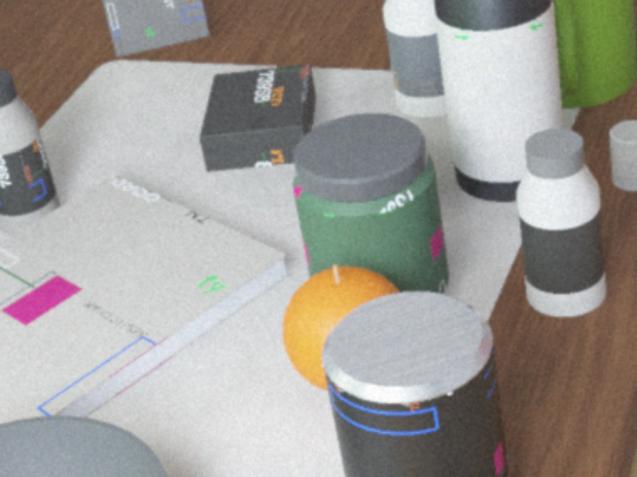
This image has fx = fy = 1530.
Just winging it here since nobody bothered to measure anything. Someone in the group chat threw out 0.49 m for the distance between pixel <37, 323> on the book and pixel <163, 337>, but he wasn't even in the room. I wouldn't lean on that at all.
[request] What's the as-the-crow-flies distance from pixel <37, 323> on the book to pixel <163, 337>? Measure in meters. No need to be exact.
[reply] 0.08
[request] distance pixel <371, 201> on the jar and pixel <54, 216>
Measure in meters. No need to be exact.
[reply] 0.26
